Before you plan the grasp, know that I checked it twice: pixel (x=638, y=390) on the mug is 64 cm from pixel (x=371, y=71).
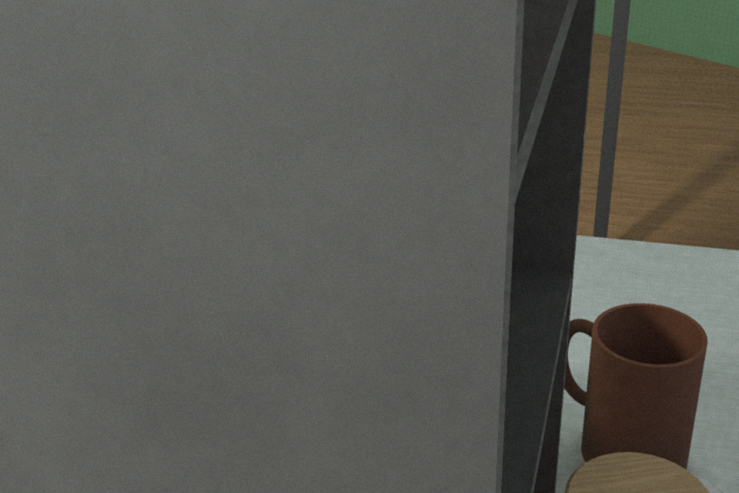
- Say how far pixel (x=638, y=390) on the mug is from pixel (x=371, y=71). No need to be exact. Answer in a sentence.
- It's 64 cm.
